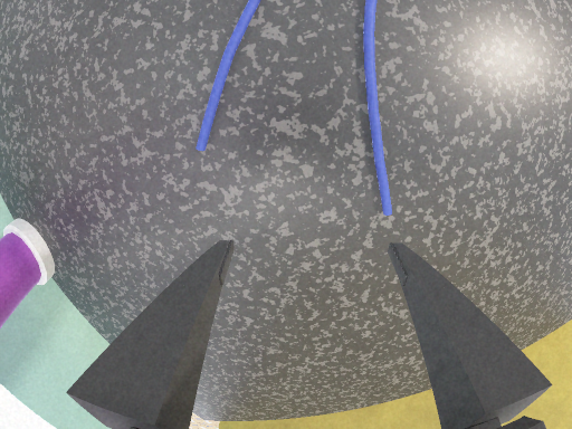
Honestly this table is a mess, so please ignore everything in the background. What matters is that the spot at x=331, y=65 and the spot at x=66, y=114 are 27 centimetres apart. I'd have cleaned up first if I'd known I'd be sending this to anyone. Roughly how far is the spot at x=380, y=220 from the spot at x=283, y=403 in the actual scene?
41.3 centimetres
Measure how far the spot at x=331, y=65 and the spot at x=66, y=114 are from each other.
27 centimetres
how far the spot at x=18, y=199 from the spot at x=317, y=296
I get 44.3 centimetres.
